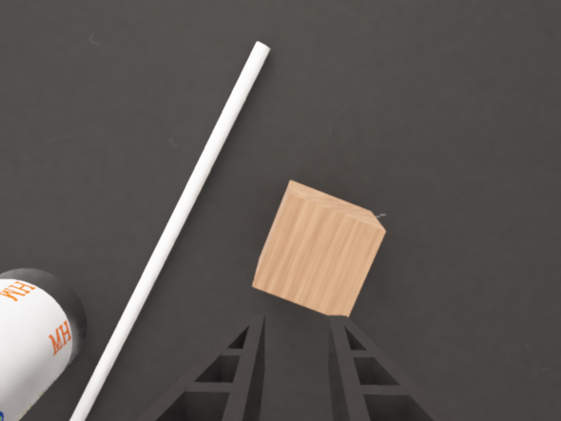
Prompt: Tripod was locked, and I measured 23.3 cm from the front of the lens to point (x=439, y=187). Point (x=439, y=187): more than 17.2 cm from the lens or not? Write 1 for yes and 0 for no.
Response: 1

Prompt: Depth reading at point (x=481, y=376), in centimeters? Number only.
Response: 25

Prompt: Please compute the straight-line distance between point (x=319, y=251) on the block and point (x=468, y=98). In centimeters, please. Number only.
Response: 9.8

